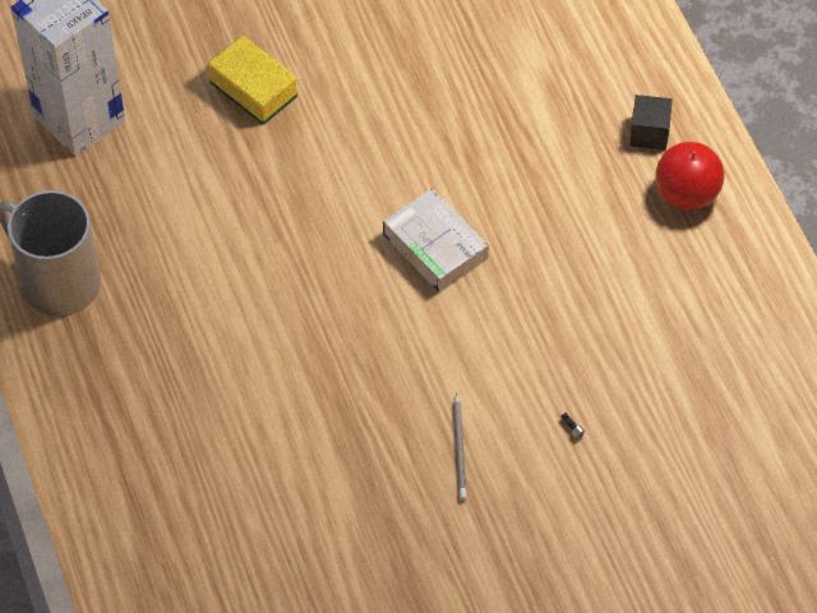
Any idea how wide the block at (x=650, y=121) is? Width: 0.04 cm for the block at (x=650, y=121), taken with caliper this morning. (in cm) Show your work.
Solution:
0.04 cm can't be right, so I'll go by the picture.
Distance from the camera ≈ 269.1 cm
Edges: (631, 120), (670, 124)
Size in the image = √((670 - 631)² + (124 - 120)²) = 39 px
Focal length ≈ 2470 px
Physical size = distance from the camera × size in the image / focal length = 269.1 × 39 / 2470 = 4.2 cm
